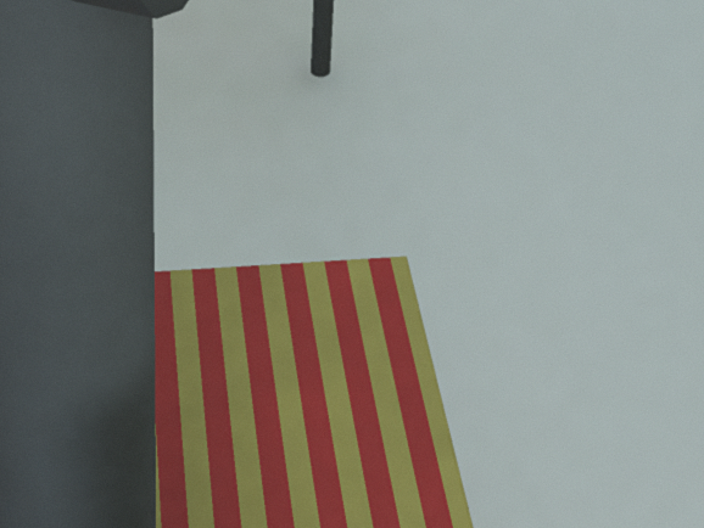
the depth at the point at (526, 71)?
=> 202.4 cm
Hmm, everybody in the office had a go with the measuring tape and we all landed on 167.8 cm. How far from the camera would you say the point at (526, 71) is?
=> 167.8 cm
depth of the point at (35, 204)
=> 27.4 cm
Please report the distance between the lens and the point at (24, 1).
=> 24.7 cm
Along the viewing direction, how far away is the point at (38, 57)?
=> 25.4 cm
